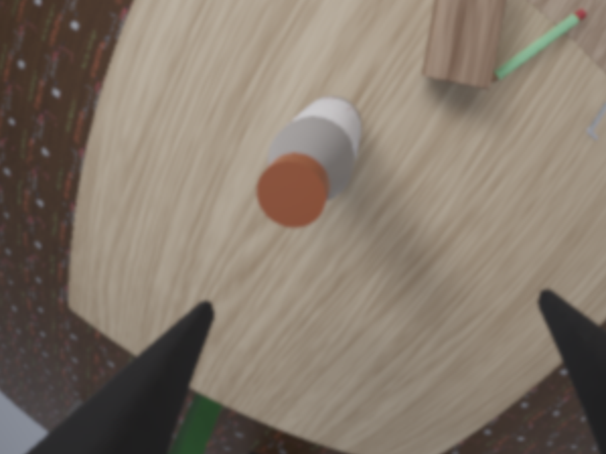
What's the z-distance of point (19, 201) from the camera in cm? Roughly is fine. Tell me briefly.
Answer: Approximately 132 cm.
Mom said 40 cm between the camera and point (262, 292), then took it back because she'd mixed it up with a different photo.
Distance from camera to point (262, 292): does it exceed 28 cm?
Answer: Yes
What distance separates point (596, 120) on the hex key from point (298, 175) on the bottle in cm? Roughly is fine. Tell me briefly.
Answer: roughly 26 cm
